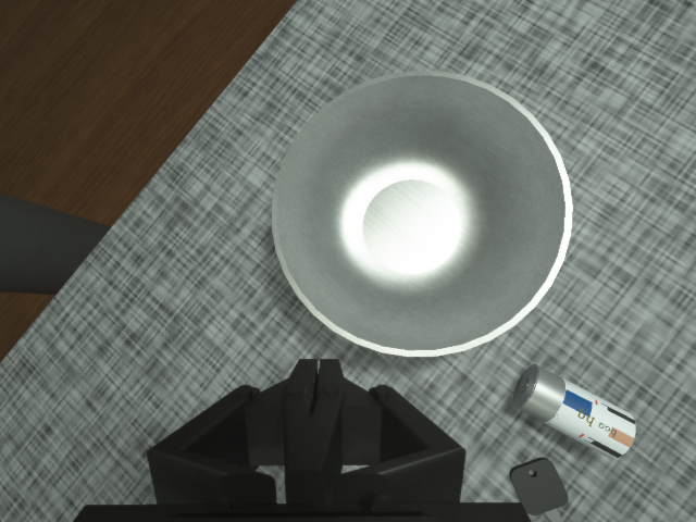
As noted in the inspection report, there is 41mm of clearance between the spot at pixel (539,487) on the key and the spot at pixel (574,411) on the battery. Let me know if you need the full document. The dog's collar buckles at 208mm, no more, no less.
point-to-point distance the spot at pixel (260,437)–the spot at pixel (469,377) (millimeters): 115
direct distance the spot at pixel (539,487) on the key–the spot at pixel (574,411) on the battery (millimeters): 41
